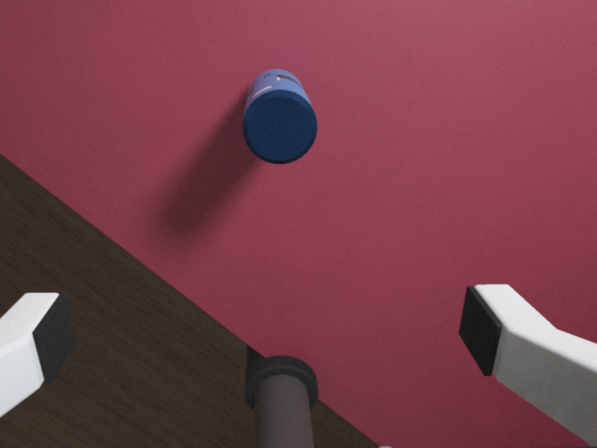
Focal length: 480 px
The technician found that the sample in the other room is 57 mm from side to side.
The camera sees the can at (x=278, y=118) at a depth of 332 mm.
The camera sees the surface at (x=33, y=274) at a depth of 1466 mm.
